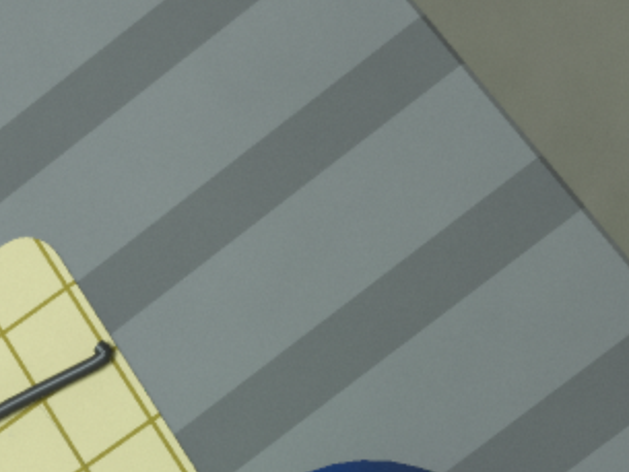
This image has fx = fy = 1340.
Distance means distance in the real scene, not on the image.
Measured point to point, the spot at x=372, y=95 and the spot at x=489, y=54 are 0.85 m apart.
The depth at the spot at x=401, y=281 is 0.41 m.
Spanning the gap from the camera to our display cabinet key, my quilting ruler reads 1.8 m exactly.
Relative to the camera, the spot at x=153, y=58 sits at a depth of 0.438 m.
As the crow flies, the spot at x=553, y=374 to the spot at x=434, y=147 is 0.078 m.
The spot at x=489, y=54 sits 1.252 m from the camera.
